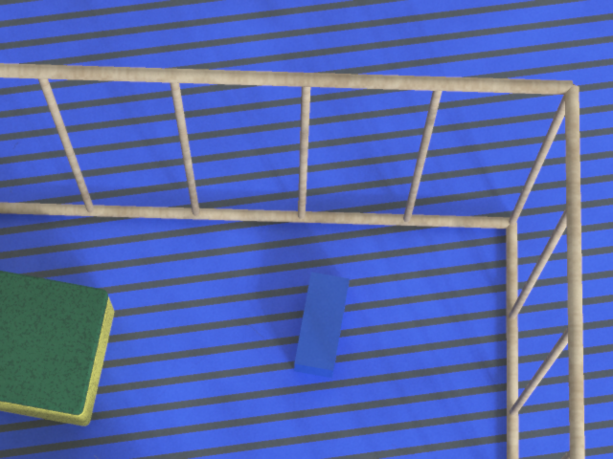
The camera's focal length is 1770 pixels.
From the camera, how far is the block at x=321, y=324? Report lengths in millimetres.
about 814 millimetres

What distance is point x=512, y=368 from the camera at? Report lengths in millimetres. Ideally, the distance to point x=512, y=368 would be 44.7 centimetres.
about 821 millimetres

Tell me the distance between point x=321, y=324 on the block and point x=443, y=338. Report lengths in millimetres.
about 60 millimetres

